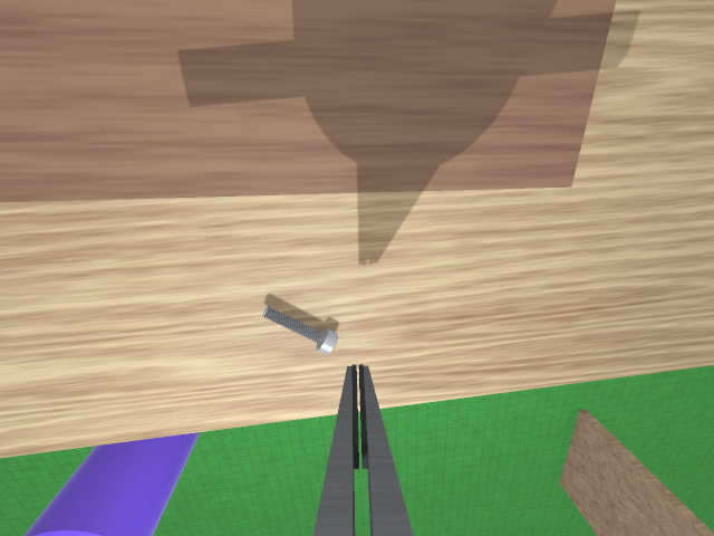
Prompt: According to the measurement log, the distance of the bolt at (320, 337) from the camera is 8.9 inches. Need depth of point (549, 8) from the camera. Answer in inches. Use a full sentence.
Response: Seen from the camera, point (549, 8) lies at a depth of 6.9 inches.

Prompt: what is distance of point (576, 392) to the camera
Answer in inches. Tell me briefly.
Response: Measured from the camera, point (576, 392) is 64.1 inches away.

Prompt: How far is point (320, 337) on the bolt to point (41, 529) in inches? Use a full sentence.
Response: As the crow flies, point (320, 337) on the bolt to point (41, 529) is 12.5 inches.

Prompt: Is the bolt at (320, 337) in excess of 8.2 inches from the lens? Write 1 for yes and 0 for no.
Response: 1

